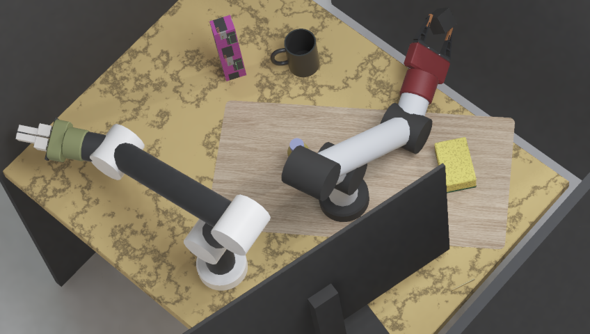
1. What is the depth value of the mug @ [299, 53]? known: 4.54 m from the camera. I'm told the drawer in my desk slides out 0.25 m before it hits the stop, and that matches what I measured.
4.54 m
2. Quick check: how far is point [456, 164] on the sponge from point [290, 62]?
About 0.51 m
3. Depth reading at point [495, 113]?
About 5.19 m
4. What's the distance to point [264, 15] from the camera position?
About 4.61 m
